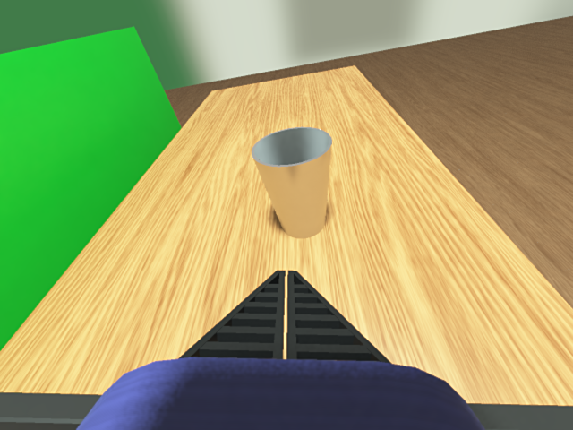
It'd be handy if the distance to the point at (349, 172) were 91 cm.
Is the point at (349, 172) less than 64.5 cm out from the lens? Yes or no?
Yes
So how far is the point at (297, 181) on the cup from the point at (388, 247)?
Approx. 13 cm
